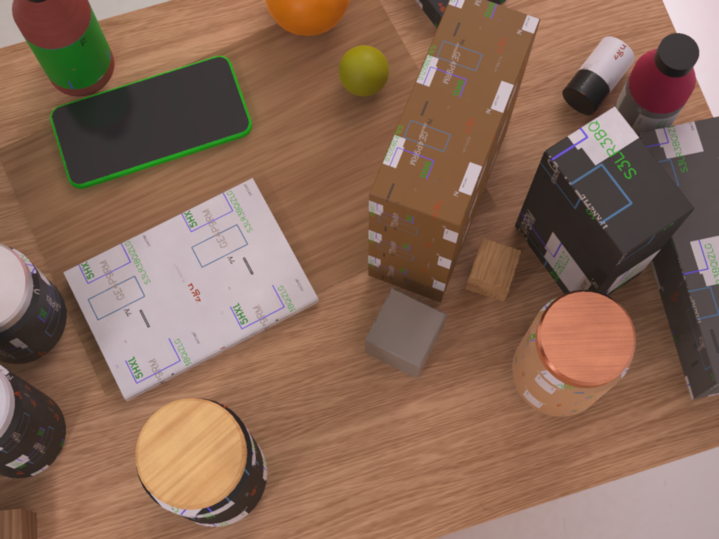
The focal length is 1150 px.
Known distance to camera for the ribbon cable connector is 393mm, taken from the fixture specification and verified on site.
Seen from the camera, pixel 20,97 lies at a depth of 992mm.
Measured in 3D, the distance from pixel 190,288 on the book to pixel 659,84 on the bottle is 401mm.
